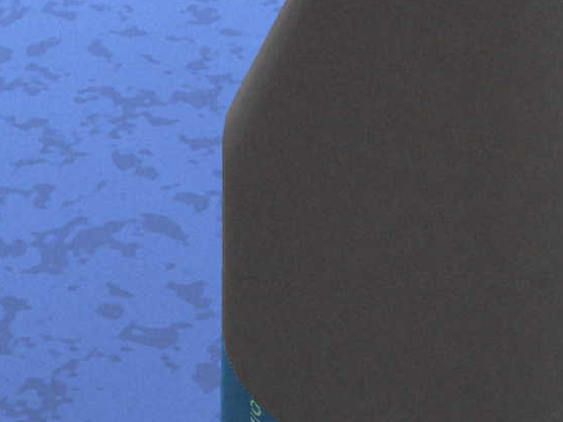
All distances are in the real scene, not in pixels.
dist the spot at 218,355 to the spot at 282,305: 27 cm
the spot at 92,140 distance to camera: 69 cm
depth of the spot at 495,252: 31 cm
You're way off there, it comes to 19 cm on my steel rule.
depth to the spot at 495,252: 19 cm
